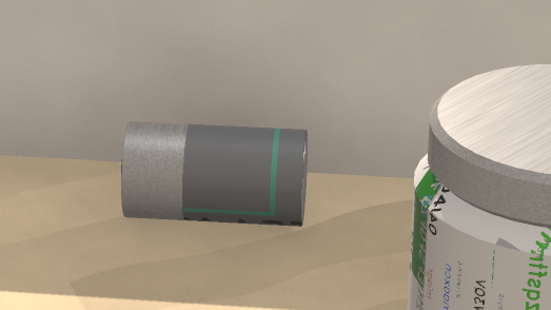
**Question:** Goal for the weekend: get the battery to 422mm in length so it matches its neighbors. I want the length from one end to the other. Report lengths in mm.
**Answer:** 62mm.

